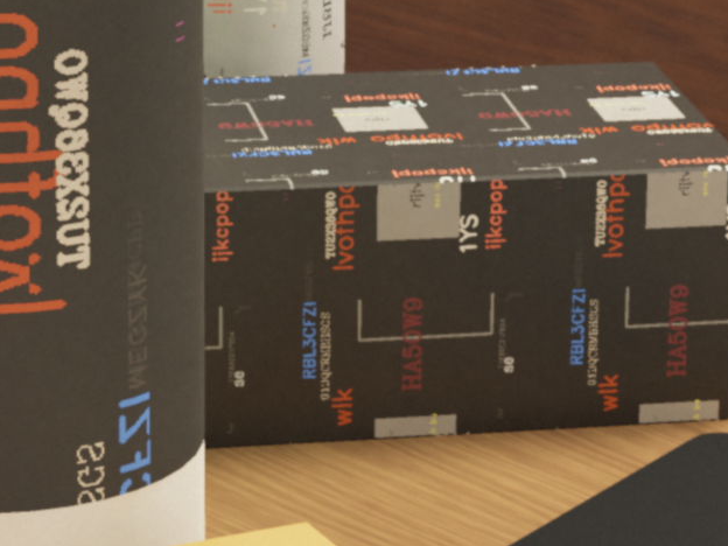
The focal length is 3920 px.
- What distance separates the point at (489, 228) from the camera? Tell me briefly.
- About 91.7 cm from the camera.
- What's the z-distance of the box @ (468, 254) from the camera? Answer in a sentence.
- The camera is 91.8 cm from the box @ (468, 254).
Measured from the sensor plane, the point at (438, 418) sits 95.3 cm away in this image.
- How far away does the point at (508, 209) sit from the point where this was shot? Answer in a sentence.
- That's 93.9 cm.
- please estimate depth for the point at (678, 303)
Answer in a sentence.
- That's 95.5 cm.
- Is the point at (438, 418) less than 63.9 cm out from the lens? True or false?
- False.
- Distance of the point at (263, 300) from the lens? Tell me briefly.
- Depth: 93.5 cm.
